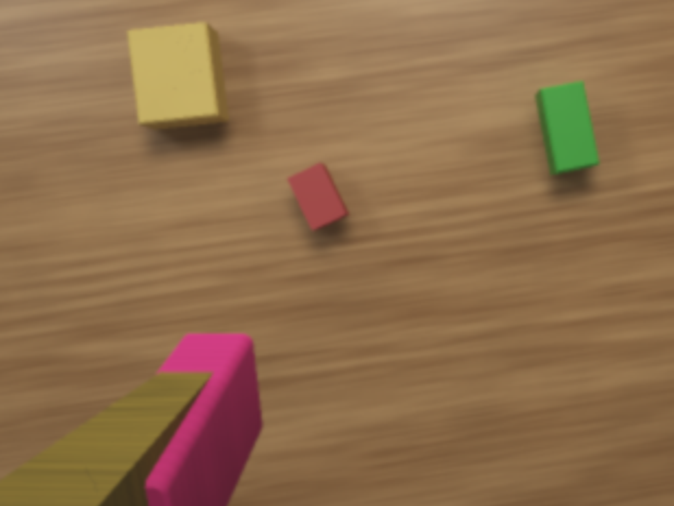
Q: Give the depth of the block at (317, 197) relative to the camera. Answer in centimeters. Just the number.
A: 42
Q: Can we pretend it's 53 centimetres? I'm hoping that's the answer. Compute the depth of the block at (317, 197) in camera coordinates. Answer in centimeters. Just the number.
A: 42
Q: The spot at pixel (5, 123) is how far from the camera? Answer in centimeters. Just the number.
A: 46
